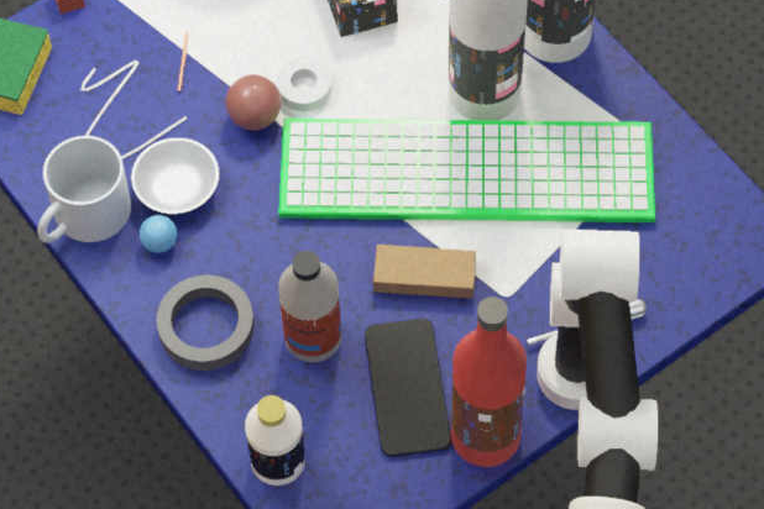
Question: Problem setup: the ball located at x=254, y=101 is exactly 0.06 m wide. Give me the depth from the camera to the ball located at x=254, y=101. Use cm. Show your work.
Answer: Real span = 6.0 cm (given)
Edge pixels: (225, 101), (281, 101)
Span in pixels = 281 − 225 = 56 px
Focal length ≈ 2330 px
Depth = focal length × real span / span in pixels = 2330 × 6.0 / 56 = 249.6 cm
